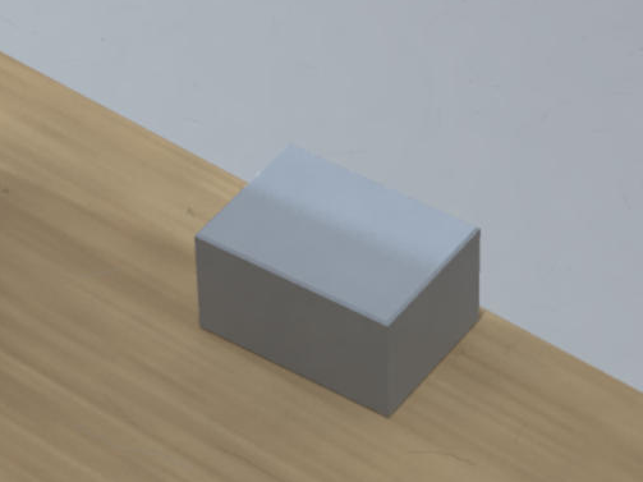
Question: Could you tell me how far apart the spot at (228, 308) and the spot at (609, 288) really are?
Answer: 131.7 centimeters.

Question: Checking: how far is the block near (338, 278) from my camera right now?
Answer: 80.6 centimeters.

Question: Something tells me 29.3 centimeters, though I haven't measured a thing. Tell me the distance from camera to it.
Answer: 80.6 centimeters.

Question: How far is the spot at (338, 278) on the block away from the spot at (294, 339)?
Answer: 2.2 centimeters.

